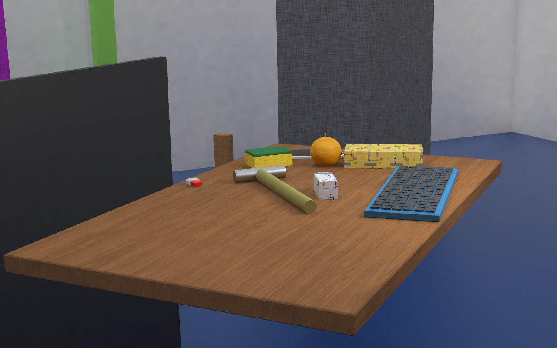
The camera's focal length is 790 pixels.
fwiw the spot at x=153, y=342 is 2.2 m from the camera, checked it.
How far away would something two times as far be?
That comes to 4.4 m.

